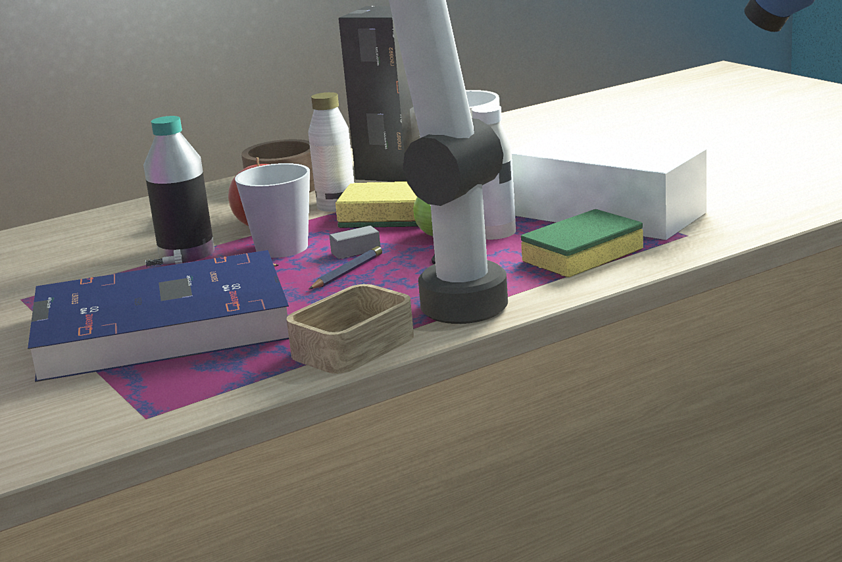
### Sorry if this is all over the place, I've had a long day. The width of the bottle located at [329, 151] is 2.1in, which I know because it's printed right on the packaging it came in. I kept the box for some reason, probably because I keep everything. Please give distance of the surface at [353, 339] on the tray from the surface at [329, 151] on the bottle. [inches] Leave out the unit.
19.8

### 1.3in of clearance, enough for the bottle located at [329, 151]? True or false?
false

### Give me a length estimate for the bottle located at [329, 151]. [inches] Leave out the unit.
5.7

